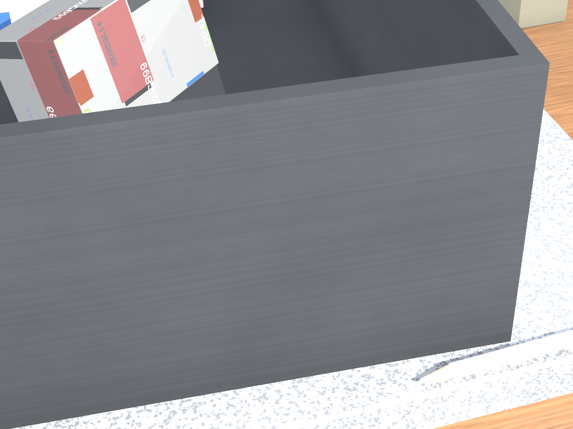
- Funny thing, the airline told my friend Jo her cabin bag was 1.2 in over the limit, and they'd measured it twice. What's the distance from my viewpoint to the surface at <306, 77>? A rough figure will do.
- 31 in
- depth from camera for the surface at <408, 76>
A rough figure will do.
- 18 in
